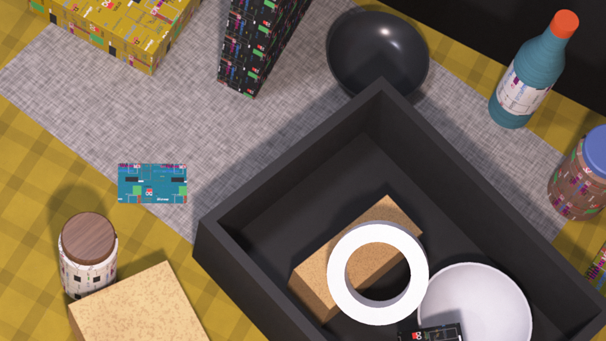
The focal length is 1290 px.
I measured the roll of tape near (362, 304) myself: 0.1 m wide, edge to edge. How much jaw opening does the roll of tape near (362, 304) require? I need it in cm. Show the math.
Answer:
Real size = 10.0 cm (from the question)
So the width is 10.0 cm.
